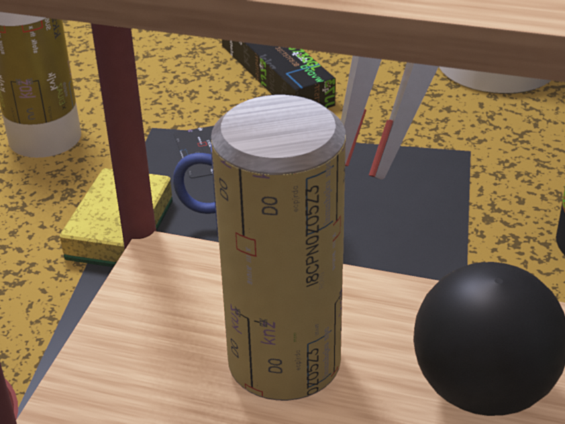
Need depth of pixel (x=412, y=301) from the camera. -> around 51.6 centimeters
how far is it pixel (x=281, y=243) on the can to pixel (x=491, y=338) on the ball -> around 9.4 centimeters
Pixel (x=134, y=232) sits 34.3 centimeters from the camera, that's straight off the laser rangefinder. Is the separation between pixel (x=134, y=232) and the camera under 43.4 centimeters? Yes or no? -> yes
